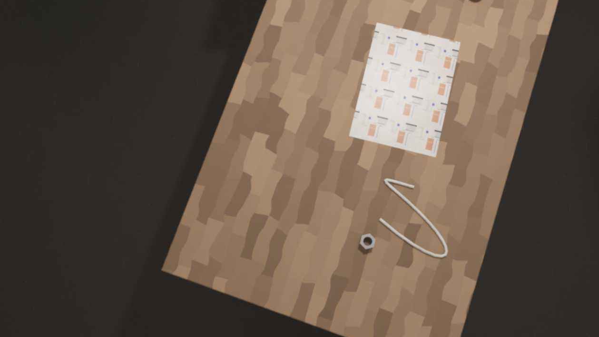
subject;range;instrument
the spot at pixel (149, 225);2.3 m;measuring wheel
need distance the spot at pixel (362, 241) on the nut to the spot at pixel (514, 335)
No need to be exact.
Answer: approx. 1 m
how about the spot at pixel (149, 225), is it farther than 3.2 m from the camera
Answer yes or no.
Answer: no
